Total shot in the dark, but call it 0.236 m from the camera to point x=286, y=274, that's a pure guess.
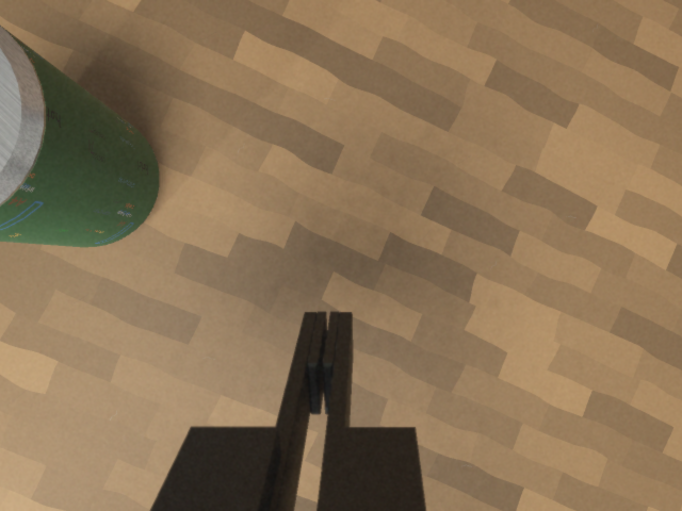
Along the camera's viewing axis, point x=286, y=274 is 0.249 m out.
